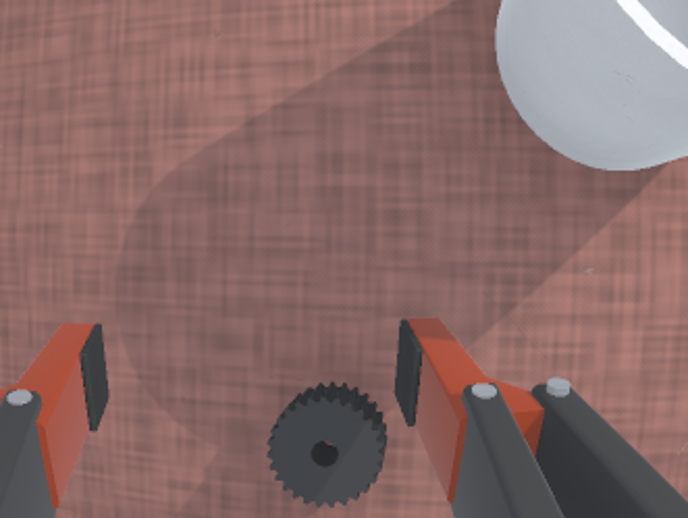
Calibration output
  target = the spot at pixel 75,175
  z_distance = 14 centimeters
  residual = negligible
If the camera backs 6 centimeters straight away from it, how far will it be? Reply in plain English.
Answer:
That would be 20 centimeters.
